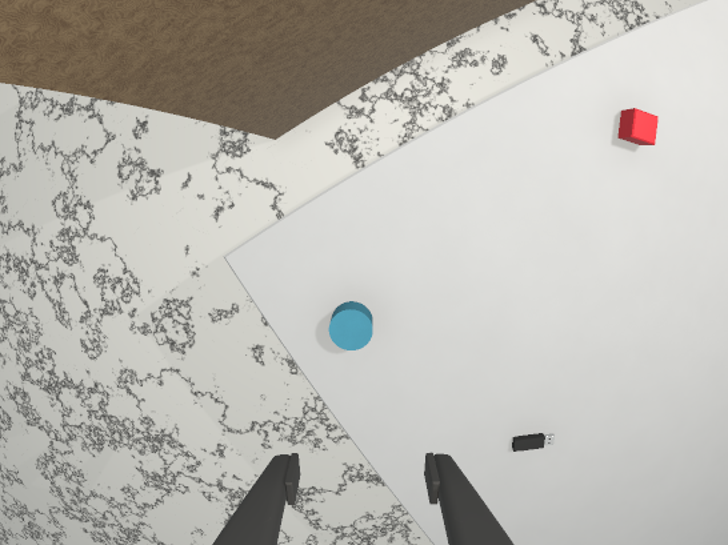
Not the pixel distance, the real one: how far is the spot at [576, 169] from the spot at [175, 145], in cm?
100.6
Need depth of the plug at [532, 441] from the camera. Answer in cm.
42.1
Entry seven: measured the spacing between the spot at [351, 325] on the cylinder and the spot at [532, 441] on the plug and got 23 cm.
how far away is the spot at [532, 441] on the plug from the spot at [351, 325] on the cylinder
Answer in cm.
23
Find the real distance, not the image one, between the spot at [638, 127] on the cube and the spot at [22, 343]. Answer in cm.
168.9
